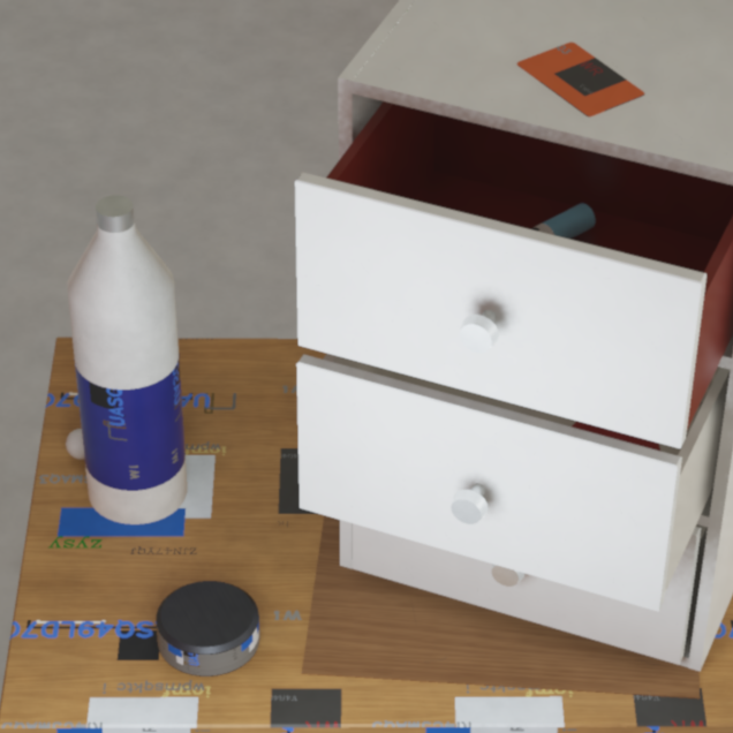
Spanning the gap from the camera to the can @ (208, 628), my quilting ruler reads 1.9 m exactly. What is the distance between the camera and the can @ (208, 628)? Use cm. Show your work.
Depth = 190.0 cm (as stated)
So the depth is 190.0 cm.
